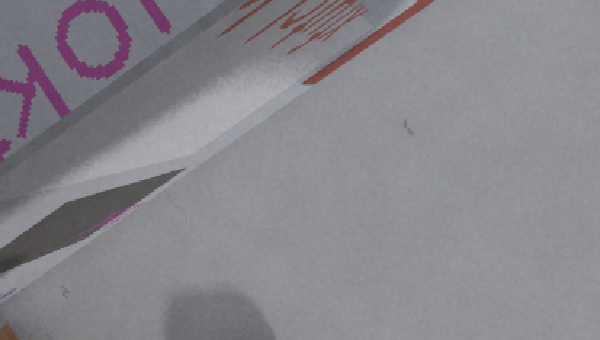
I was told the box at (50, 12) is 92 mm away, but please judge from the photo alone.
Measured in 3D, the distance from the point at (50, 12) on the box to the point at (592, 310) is 118 mm.
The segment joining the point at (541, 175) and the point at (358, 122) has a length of 32 mm.
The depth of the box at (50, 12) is 73 mm.
